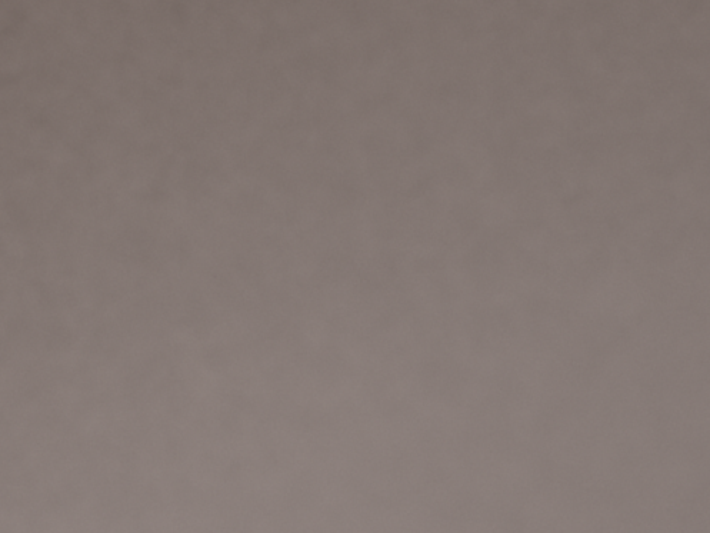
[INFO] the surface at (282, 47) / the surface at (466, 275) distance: 1.2 inches.
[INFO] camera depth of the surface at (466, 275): 11.1 inches.
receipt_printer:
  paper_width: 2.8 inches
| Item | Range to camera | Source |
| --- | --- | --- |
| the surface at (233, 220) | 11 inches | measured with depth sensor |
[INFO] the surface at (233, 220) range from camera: 11 inches.
